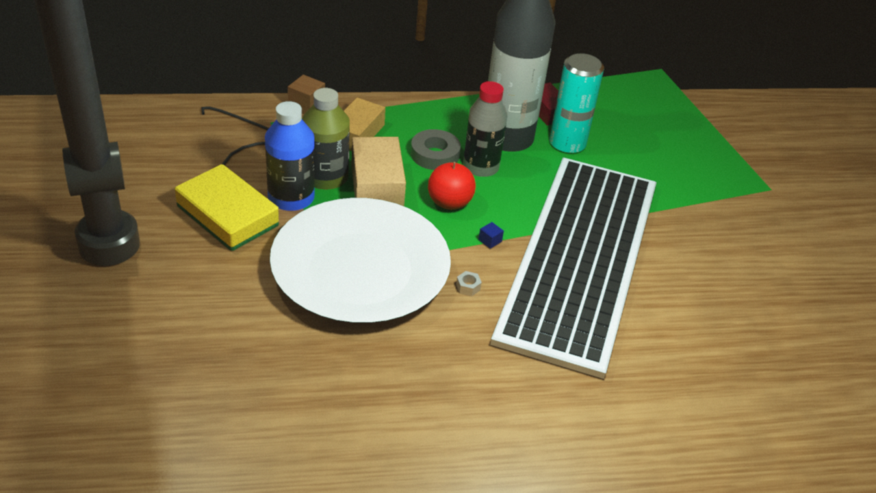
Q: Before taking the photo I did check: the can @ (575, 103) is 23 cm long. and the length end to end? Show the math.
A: True span = 23.0 cm, as given
So the length is 23.0 cm.
